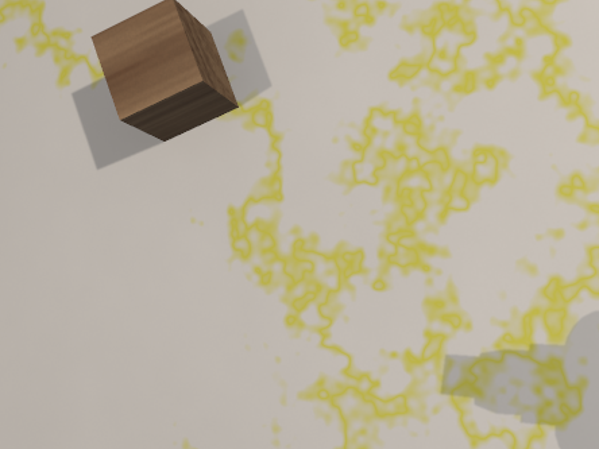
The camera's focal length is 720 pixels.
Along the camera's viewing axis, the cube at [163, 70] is 9 inches out.
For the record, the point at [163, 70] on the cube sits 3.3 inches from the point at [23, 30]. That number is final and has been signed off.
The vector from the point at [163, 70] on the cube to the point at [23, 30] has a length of 3.3 inches.
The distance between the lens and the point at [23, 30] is 11.1 inches.
